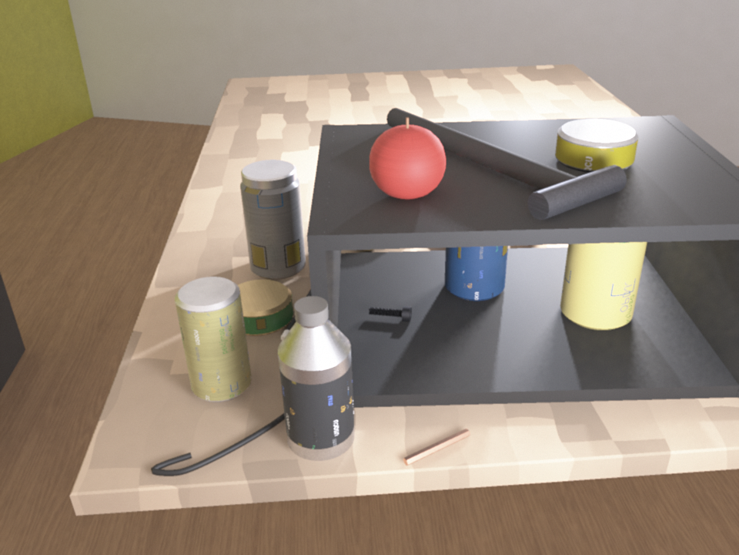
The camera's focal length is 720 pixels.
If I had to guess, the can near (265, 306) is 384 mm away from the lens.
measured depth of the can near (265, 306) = 869 mm.
